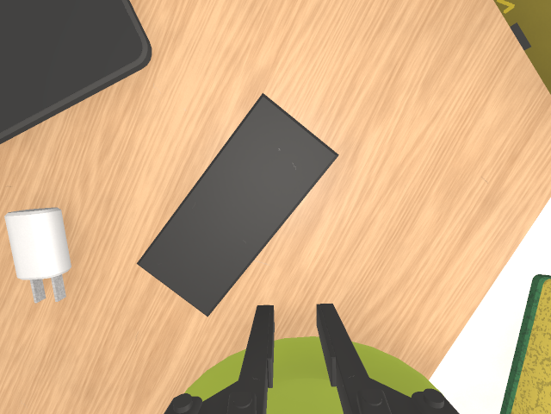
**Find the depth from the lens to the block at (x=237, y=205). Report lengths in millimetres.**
Close to 111 millimetres.

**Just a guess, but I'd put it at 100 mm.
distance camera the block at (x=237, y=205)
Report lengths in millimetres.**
Roughly 111 millimetres from the viewpoint.

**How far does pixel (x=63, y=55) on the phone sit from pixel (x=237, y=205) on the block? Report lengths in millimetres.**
Straight line: 130 millimetres.

